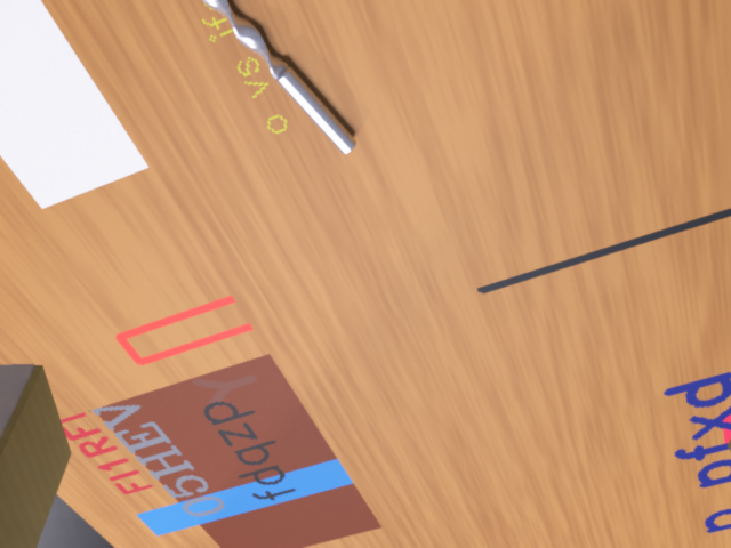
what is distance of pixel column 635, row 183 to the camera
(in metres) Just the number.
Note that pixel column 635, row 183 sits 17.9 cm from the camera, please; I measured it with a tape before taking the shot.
0.179
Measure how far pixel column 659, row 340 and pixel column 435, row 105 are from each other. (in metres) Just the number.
0.102
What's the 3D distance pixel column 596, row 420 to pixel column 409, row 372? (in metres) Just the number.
0.065
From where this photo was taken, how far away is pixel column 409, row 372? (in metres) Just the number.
0.215
